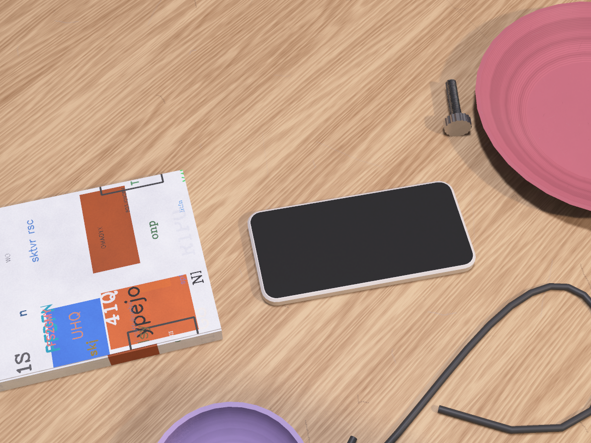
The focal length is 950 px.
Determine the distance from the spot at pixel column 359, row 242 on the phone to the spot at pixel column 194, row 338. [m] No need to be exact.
0.12 meters.

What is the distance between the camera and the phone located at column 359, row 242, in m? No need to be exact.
0.62 meters.

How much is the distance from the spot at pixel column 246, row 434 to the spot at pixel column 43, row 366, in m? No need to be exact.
0.13 meters.

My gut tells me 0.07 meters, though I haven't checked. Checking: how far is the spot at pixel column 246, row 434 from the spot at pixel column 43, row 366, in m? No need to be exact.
0.13 meters.

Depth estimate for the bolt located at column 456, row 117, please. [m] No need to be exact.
0.66 meters.

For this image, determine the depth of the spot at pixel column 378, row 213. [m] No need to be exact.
0.63 meters.

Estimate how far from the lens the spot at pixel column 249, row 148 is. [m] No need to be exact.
0.67 meters.

